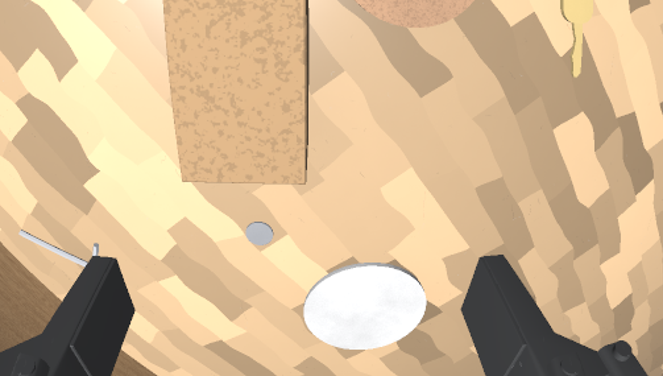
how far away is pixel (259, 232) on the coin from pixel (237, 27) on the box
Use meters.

Somewhere around 0.149 meters.

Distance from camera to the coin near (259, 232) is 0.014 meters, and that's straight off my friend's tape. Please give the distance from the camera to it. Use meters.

That 0.014 meters doesn't fit this picture. I'd estimate 0.26 meters.

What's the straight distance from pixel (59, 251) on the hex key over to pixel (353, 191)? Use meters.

~0.237 meters

